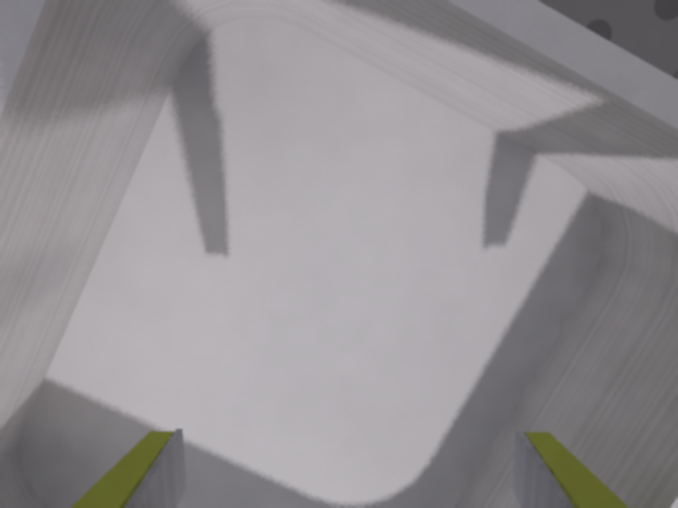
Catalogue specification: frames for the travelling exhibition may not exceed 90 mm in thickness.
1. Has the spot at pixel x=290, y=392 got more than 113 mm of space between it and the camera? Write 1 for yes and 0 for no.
1
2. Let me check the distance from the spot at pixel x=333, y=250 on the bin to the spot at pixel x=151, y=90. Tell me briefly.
79 mm or so.
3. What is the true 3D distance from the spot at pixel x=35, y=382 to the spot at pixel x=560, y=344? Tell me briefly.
~191 mm
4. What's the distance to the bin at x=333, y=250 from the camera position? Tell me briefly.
Close to 174 mm.
